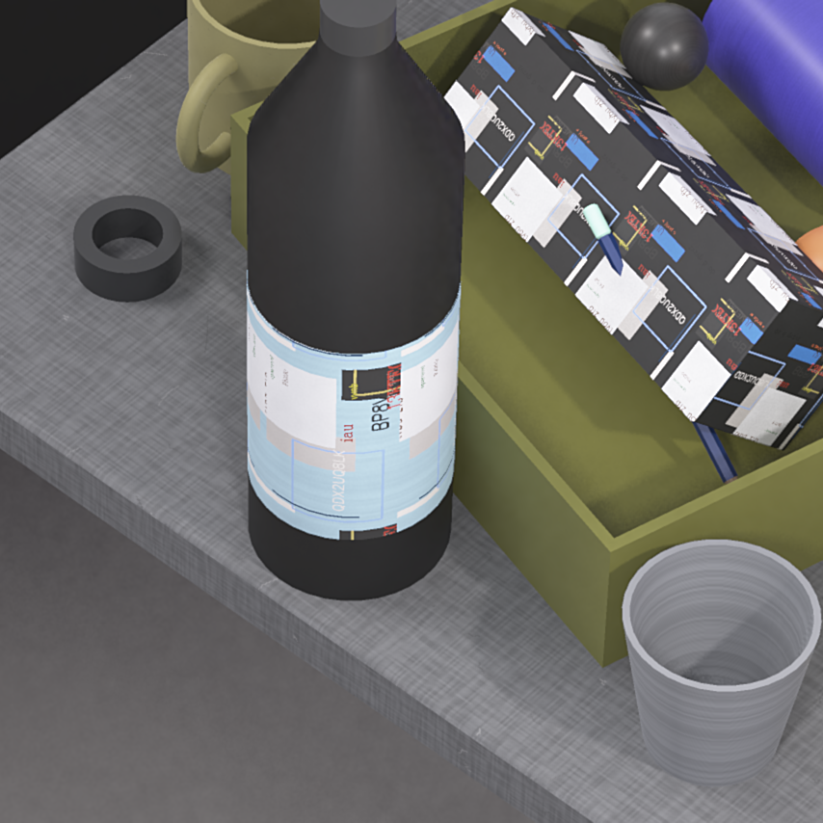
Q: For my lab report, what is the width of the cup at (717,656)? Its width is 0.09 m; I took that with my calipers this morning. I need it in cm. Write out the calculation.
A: True size ≈ 9.0 cm (given)
Answer: 9.0 cm
